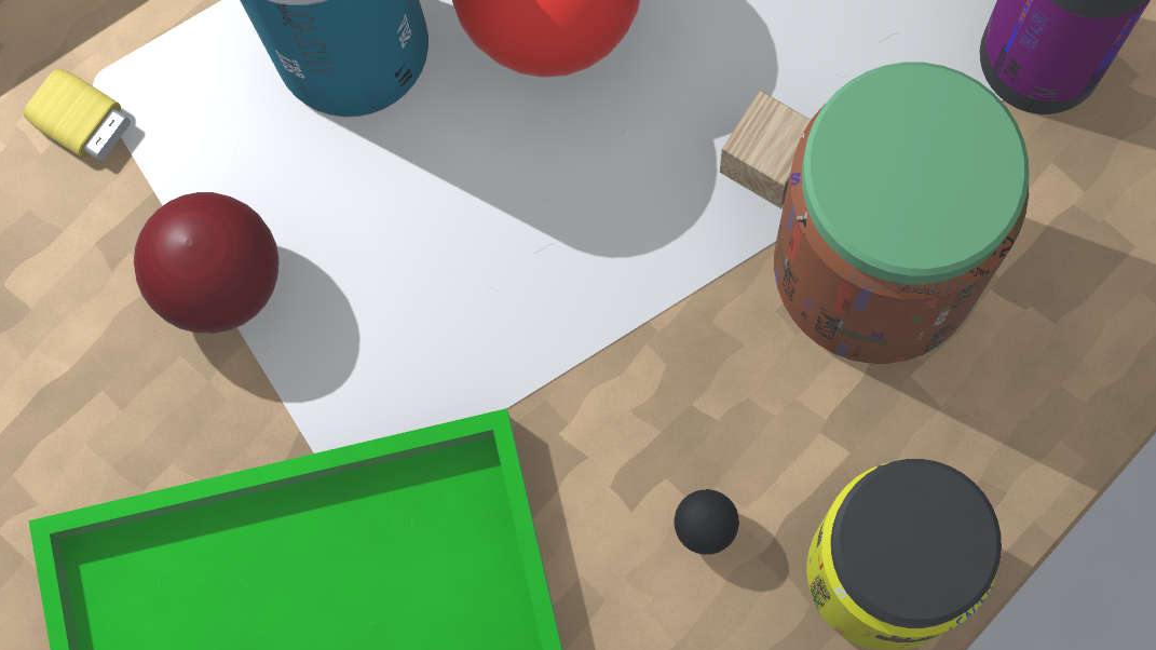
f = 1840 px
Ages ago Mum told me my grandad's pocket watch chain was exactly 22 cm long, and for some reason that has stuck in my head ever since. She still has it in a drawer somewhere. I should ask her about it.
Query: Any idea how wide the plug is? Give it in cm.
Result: Around 2.8 cm.
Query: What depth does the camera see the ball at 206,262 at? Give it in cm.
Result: Around 71.1 cm.
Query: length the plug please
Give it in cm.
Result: Around 4 cm.
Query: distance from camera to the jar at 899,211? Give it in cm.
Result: Around 63.9 cm.
